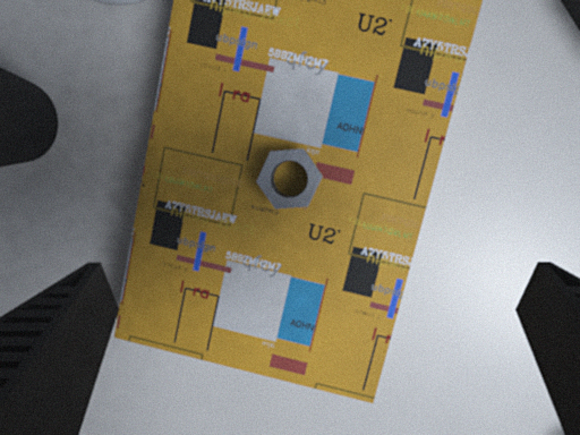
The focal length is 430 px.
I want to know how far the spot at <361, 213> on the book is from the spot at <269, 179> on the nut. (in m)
approximately 0.048m

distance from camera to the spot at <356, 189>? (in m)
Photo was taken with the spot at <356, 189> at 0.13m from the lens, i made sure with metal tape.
0.13m

